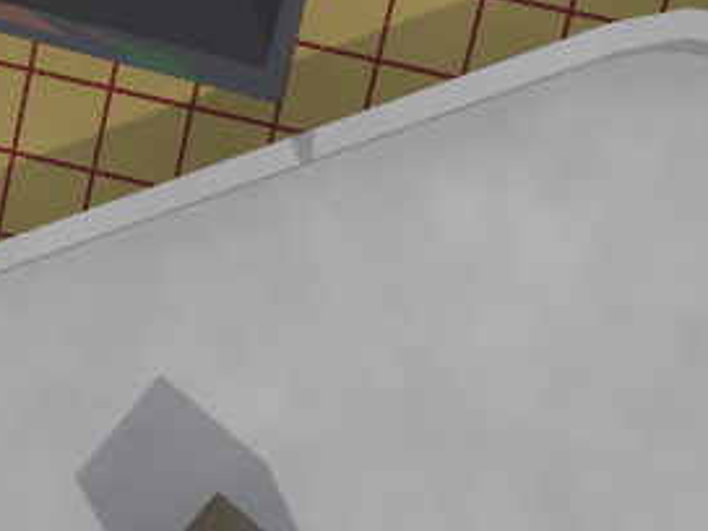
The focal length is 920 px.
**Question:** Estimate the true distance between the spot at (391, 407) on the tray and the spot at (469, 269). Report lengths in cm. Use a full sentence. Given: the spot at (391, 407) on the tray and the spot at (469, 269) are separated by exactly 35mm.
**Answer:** A string stretched from the spot at (391, 407) on the tray to the spot at (469, 269) would measure 3.5cm.

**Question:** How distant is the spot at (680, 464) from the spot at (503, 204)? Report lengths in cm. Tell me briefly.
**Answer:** Straight-line distance, the spot at (503, 204) to the spot at (680, 464): 6.9cm.

